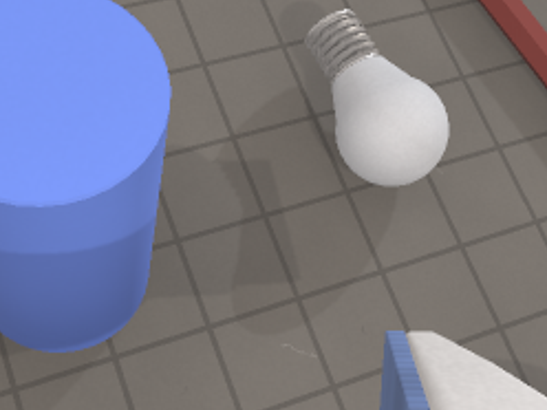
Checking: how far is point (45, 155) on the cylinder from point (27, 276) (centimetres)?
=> A string stretched from point (45, 155) on the cylinder to point (27, 276) would measure 2.6cm.
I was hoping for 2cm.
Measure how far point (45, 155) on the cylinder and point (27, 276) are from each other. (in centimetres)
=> As the crow flies, point (45, 155) on the cylinder to point (27, 276) is 2.6cm.
